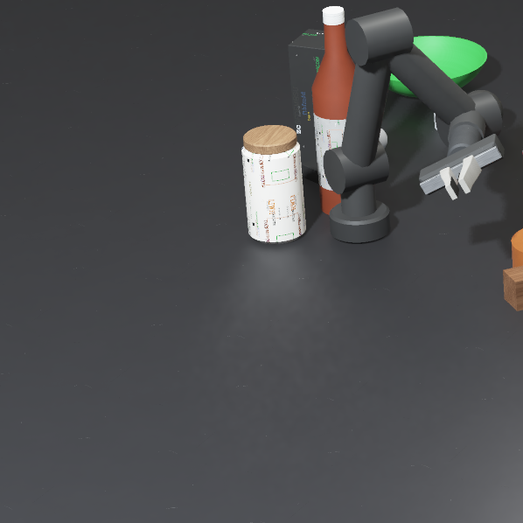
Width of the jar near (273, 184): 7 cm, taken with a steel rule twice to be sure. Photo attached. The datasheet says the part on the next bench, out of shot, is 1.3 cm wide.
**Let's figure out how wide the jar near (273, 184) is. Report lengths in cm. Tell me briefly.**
You said it's 7 cm.

